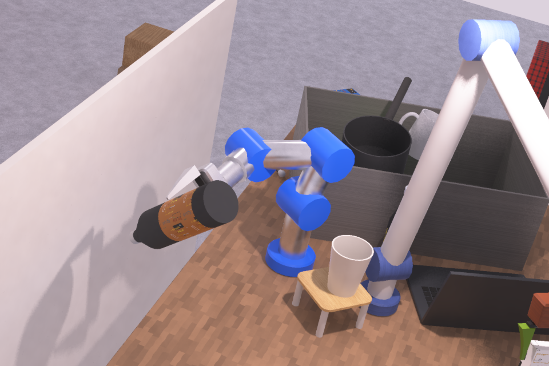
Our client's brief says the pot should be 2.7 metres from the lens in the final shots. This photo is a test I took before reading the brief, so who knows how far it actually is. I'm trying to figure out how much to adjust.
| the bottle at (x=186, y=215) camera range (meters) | 1.94 |
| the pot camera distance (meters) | 2.49 |
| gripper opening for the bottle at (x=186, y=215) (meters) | 0.09 |
